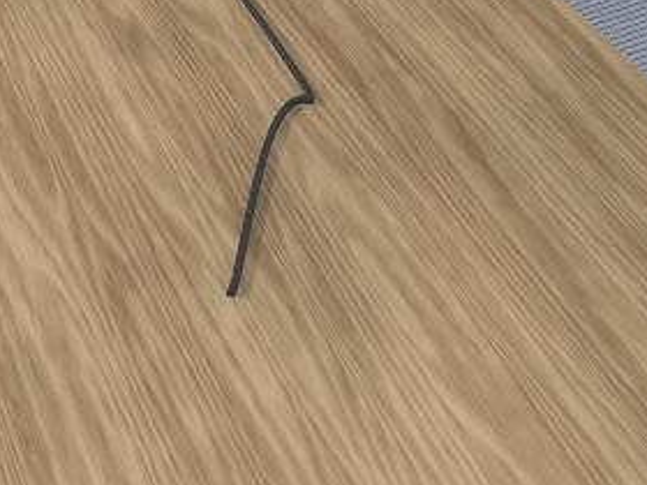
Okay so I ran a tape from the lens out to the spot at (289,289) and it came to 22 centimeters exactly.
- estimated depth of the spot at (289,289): 22 centimeters.
